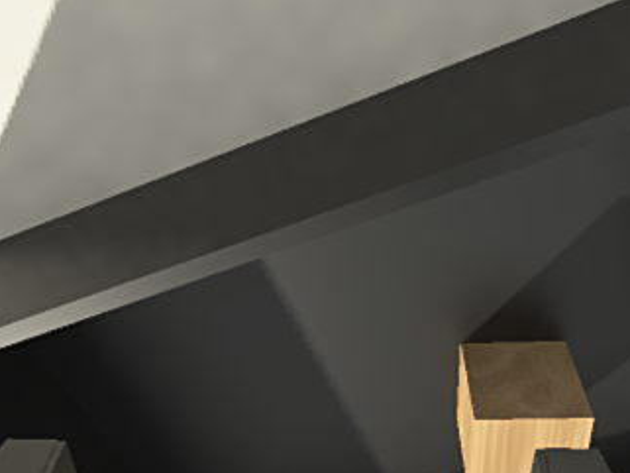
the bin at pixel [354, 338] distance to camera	0.21 m
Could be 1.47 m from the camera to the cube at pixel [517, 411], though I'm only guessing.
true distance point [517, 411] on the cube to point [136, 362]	0.11 m
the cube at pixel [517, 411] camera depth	0.18 m
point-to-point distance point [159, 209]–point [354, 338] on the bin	0.07 m
